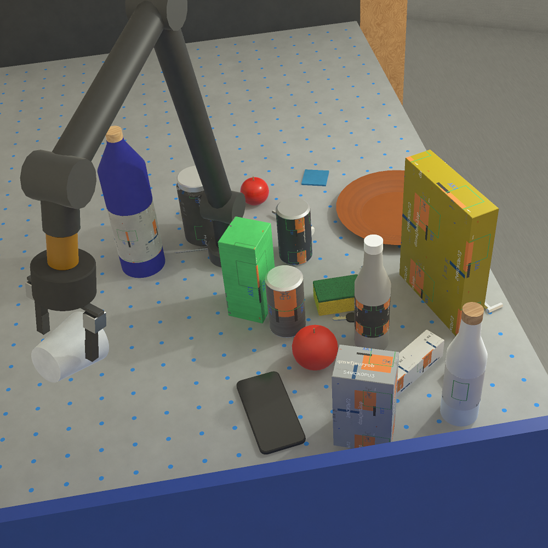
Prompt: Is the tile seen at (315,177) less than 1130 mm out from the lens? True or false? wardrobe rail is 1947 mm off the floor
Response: False

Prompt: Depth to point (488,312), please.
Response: About 1466 mm

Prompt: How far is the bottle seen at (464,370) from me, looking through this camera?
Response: About 1200 mm

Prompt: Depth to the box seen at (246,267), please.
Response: About 1404 mm

